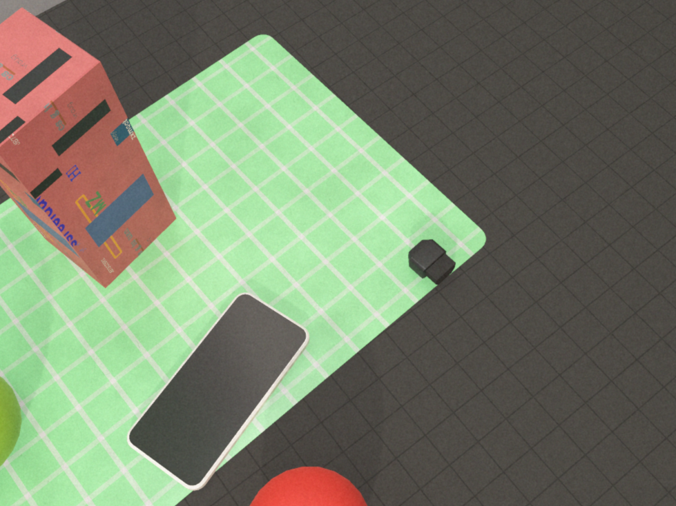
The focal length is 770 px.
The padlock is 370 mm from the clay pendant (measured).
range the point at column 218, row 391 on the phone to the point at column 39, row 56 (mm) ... 254
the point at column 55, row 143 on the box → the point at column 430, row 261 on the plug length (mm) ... 279
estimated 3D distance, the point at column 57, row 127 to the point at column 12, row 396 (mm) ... 194
